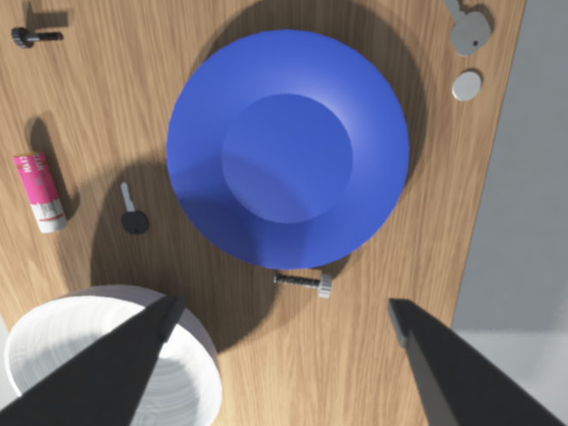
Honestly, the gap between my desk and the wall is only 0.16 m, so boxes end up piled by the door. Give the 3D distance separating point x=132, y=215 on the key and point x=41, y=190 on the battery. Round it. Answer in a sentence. Measured in 3D, the distance from point x=132, y=215 on the key to point x=41, y=190 on the battery is 0.08 m.
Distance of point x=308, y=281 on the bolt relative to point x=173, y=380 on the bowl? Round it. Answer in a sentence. Between point x=173, y=380 on the bowl and point x=308, y=281 on the bolt, the distance is 0.2 m.
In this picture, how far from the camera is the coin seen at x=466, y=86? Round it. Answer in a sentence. The distance from the camera to the coin seen at x=466, y=86 is 0.24 m.
